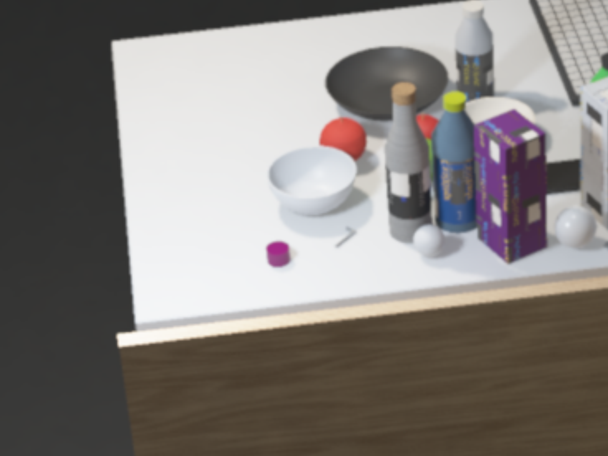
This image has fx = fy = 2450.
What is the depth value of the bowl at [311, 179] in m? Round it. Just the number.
3.4
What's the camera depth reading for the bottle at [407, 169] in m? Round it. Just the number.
3.3
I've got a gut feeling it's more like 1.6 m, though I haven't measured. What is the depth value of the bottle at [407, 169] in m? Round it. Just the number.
3.3
